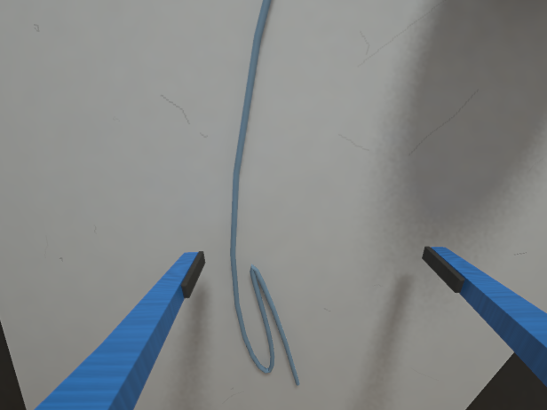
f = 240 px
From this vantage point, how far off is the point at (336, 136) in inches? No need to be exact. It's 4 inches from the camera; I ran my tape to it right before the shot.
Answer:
4 inches.
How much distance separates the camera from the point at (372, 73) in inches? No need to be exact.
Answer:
Roughly 4 inches.
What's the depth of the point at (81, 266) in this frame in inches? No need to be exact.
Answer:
Roughly 5 inches.
